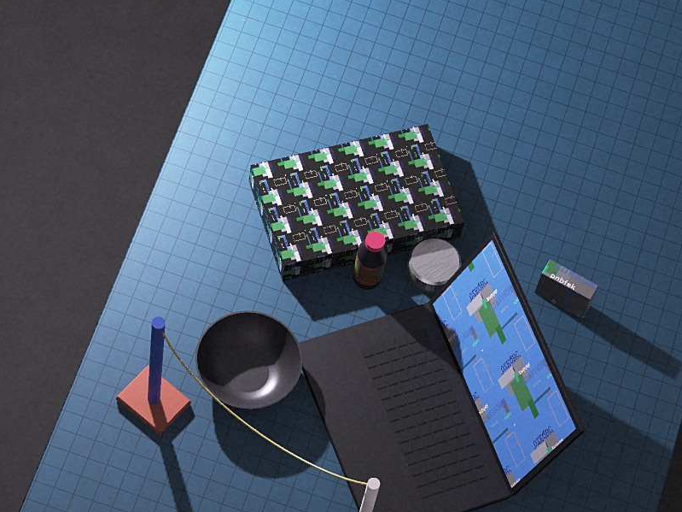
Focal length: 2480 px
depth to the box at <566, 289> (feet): 12.8
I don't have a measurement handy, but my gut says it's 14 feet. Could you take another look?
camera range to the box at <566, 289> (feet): 12.8
